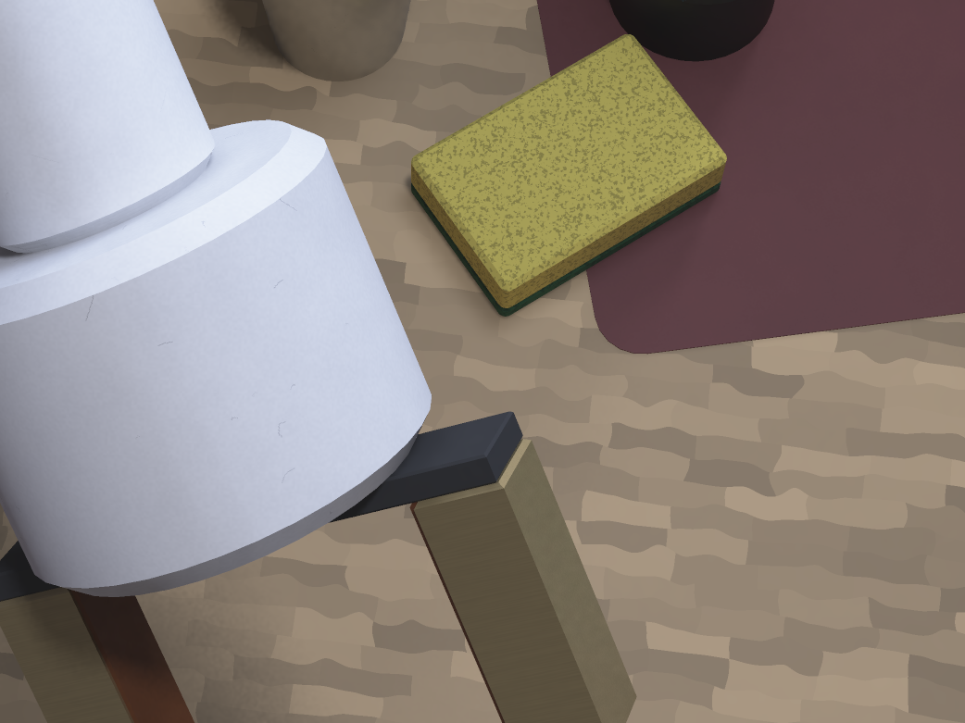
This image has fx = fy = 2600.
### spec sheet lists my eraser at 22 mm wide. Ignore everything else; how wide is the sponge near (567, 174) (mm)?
63 mm

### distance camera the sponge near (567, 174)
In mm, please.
879 mm

